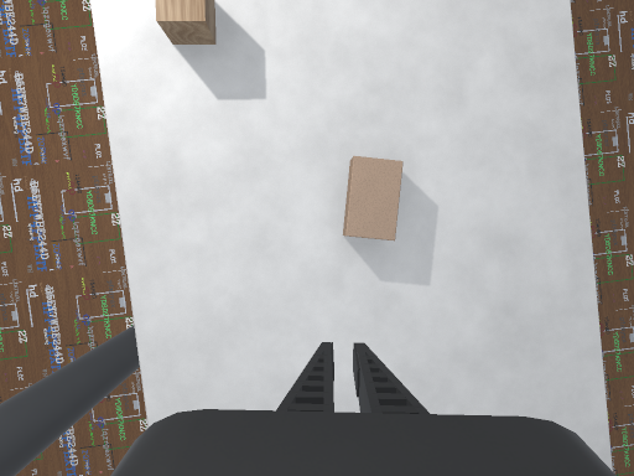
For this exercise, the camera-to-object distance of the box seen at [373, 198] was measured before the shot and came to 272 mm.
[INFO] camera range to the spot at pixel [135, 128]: 283 mm
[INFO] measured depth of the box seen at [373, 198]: 272 mm
